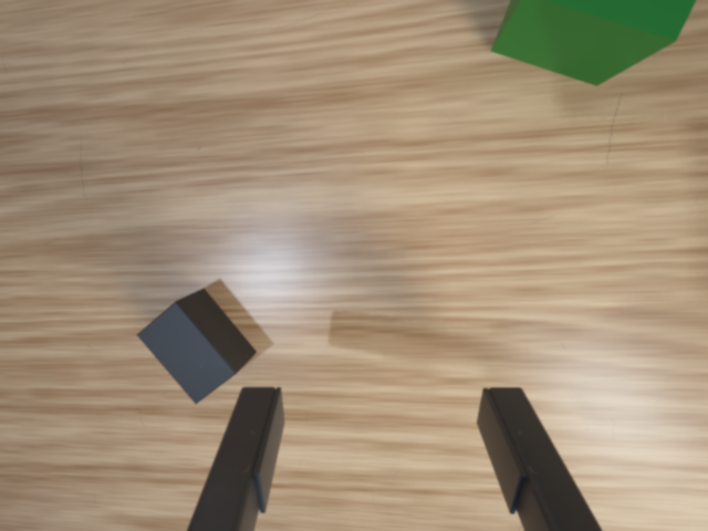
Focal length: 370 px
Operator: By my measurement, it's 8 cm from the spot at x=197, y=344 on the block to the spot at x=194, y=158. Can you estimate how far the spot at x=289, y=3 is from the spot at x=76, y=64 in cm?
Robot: 10 cm
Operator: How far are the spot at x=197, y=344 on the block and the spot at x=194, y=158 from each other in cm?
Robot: 8 cm
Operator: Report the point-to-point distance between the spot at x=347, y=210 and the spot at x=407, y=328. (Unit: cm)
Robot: 6 cm
